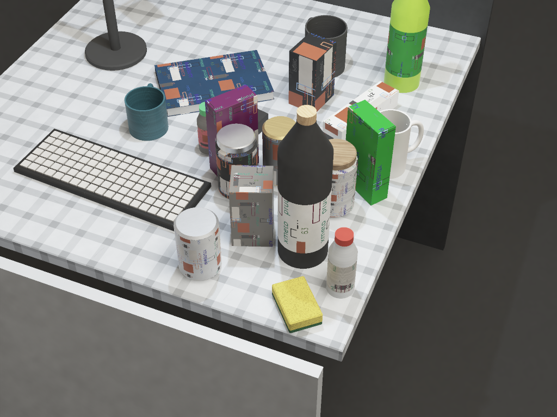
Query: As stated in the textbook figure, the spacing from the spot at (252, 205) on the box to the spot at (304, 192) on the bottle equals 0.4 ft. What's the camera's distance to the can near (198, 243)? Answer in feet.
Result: 4.4
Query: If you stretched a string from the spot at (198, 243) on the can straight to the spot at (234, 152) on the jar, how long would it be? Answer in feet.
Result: 0.6
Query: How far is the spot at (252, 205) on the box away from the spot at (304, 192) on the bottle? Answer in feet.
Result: 0.4
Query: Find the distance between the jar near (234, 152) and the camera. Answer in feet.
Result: 4.8
